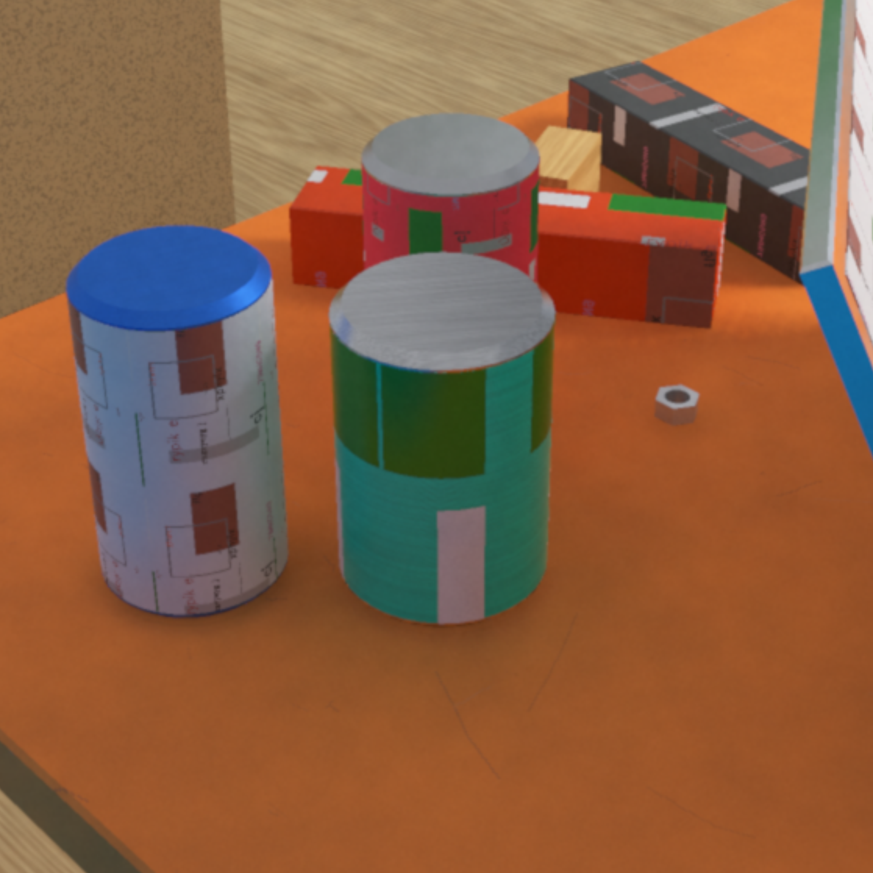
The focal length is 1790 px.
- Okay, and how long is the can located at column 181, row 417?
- Approximately 13.3cm
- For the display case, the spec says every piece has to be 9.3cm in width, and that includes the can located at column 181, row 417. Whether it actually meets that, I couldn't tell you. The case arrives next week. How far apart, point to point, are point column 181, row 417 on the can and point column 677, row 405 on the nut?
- Approximately 22.9cm
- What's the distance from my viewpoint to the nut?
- Approximately 71.9cm
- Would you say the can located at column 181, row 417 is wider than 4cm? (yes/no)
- Yes
